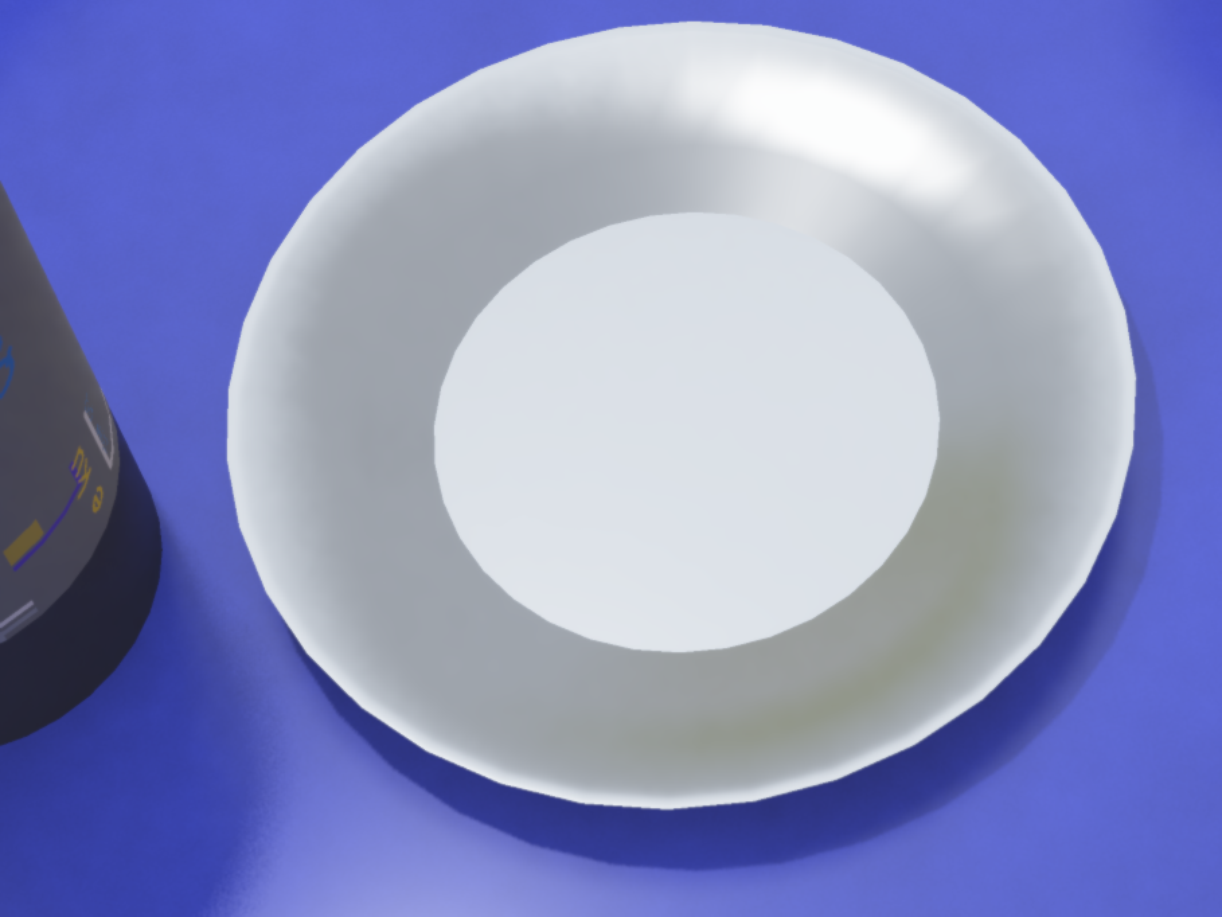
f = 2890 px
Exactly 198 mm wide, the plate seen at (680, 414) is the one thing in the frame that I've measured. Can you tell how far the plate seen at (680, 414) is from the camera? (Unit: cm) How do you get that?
True size ≈ 19.8 cm, as given
Endpoints: (229, 391), (1132, 438)
Size in the image = √((1132 - 229)² + (438 - 391)²) = 904 px
Depth = focal length · true size / size in the image = 2890 · 19.8 / 904 = 63.3 cm
